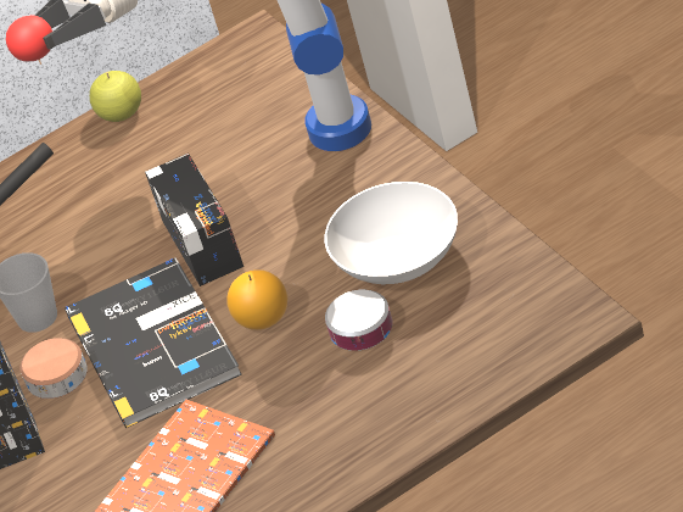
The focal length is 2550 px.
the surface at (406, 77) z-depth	16 feet.
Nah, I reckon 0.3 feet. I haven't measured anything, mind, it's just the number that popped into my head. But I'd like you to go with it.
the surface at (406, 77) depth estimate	16 feet.
